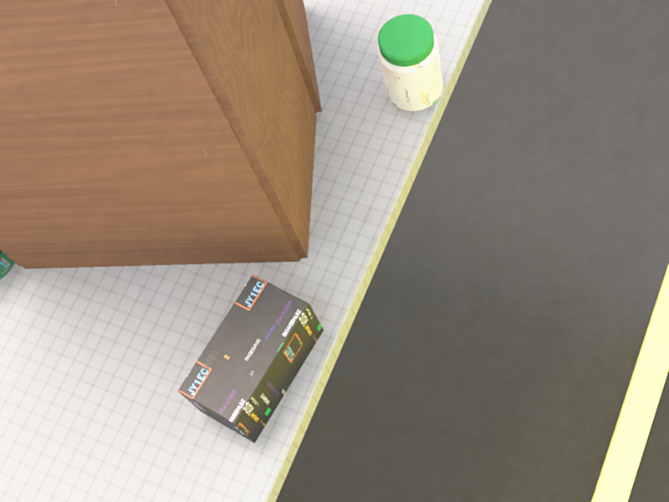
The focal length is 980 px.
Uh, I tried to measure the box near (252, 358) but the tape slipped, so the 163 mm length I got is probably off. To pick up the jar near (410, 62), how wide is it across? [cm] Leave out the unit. 5.9
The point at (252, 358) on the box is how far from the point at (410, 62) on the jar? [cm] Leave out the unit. 32.7
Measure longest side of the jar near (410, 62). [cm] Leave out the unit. 10.3
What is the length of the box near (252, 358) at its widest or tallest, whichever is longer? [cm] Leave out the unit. 13
